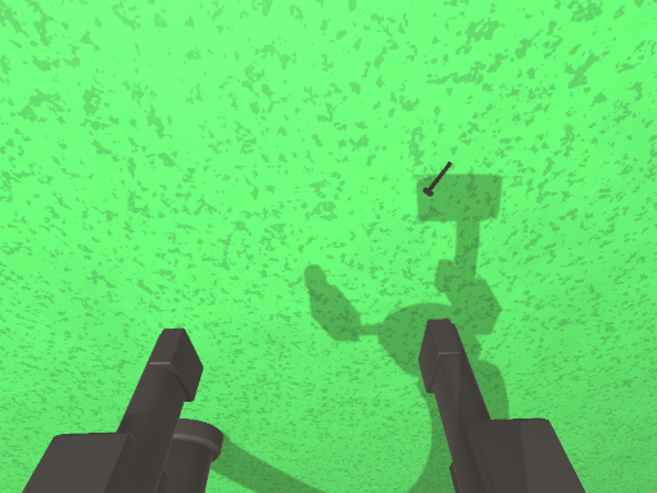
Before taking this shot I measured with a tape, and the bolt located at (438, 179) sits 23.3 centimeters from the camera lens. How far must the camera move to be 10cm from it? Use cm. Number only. 13.3
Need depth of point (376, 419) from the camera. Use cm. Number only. 45.4
